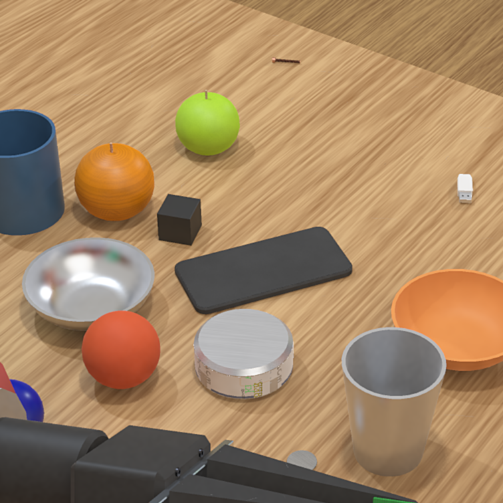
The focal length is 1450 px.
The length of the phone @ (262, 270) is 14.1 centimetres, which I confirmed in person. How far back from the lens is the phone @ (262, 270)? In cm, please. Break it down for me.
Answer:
Physical span = 14.1 cm (as stated)
Edges: (184, 290), (340, 248)
Apparent span = sqrt((340 - 184)**2 + (290 - 248)**2) = 162 px
Distance from the camera = focal length * physical span / apparent span = 1450 * 14.1 / 162 = 126.2 cm
